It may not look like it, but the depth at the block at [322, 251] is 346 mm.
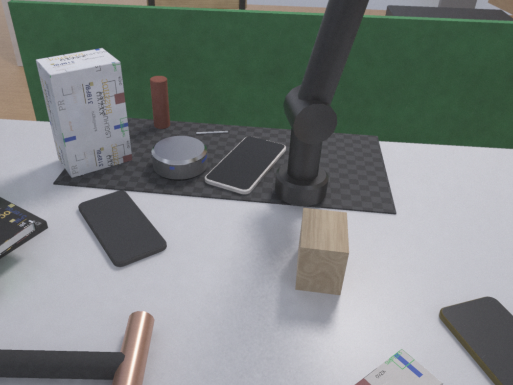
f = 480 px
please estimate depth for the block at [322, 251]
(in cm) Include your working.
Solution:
Distance: about 34.6 cm (given)
No estimate is needed, so the answer is 34.6 cm.
